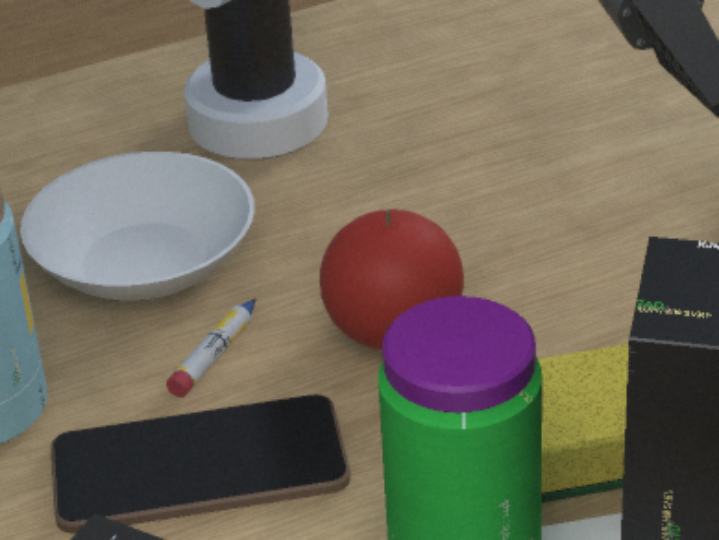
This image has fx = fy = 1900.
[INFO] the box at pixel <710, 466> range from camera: 0.77 meters
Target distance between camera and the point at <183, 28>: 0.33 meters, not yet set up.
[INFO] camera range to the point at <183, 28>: 3.04 meters
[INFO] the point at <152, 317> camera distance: 1.1 meters
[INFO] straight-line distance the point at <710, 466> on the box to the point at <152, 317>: 0.43 meters
